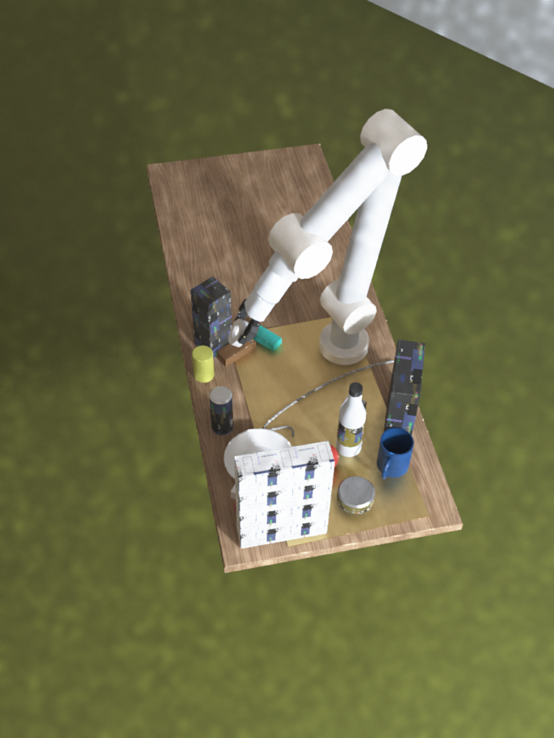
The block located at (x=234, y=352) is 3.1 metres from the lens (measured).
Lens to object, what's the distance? 3.1 metres
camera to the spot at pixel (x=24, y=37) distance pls 6.24 metres
